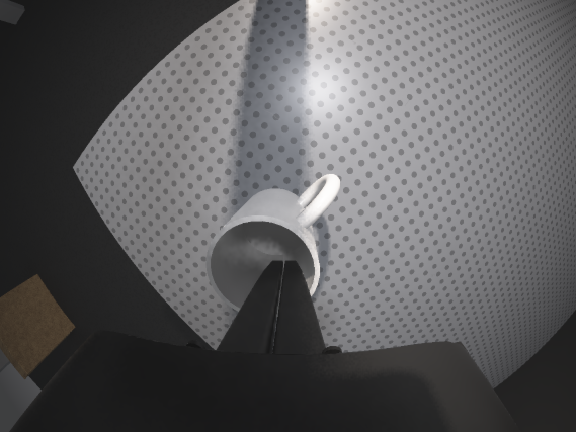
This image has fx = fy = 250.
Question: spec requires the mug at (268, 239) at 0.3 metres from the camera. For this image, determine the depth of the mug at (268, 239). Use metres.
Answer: 0.242 metres

